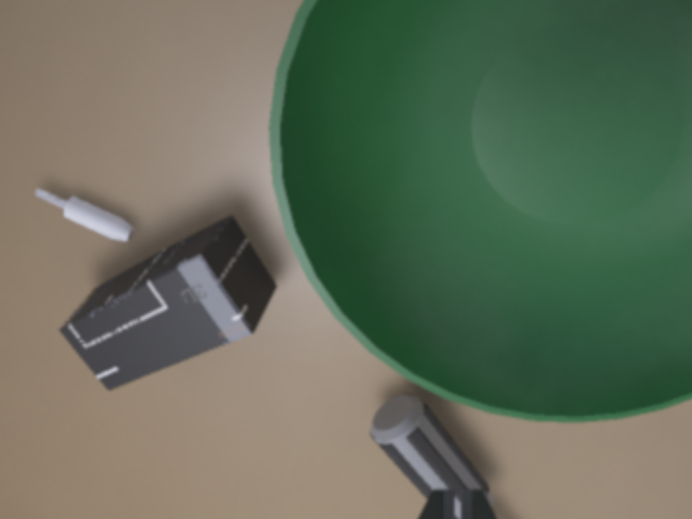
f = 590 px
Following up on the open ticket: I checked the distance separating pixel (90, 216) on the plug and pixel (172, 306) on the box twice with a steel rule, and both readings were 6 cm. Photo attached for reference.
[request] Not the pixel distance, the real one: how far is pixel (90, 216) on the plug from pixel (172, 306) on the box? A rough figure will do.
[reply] 6 cm.
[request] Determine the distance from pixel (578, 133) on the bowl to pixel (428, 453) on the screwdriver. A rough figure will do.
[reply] Approx. 15 cm.
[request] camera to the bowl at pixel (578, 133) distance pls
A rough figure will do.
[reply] Approx. 19 cm.
